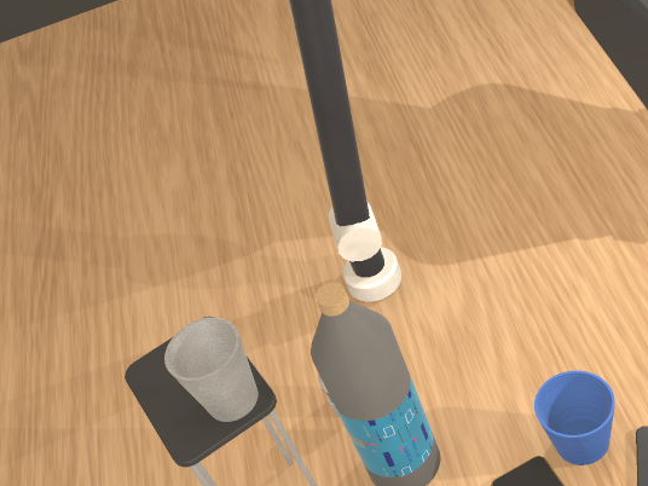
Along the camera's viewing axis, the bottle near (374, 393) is 106.5 centimeters out.
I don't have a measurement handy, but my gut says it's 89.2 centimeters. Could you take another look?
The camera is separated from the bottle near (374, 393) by 106.5 centimeters.
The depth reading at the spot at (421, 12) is 185.6 centimeters.
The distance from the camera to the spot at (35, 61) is 212 centimeters.
